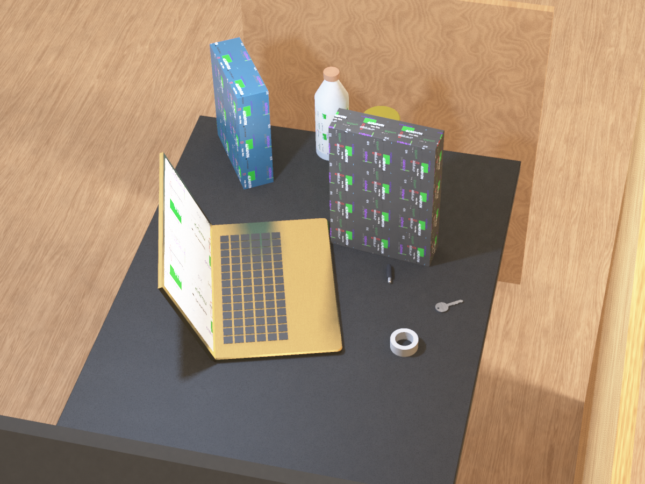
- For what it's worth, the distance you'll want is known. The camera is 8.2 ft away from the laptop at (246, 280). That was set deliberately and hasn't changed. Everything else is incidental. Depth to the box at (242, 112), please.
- The range from the camera to the box at (242, 112) is 8.4 ft.
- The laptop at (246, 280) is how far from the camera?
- The camera depth at the laptop at (246, 280) is 8.2 ft.
